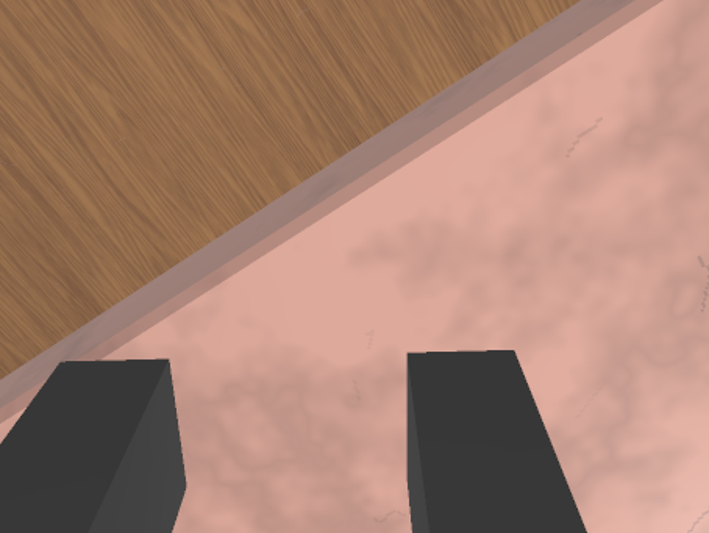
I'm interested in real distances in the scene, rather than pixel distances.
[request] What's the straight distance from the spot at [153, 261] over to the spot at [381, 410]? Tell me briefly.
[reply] It comes to 931 mm.
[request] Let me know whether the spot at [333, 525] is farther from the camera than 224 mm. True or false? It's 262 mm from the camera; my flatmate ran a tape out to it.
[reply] true
